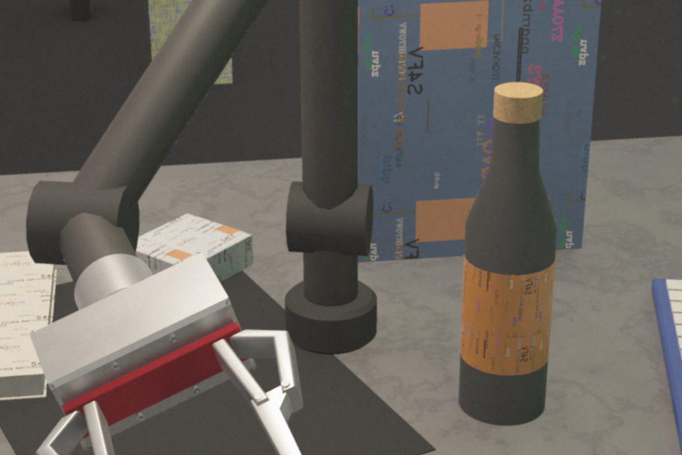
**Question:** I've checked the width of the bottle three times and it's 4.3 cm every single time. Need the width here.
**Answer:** 4.3 cm

